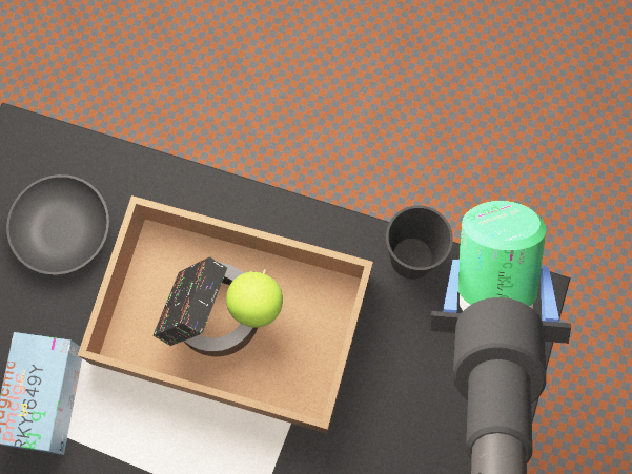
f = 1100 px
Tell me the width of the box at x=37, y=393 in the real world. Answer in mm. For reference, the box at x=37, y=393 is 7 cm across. 70 mm
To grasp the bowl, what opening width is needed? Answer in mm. 105 mm
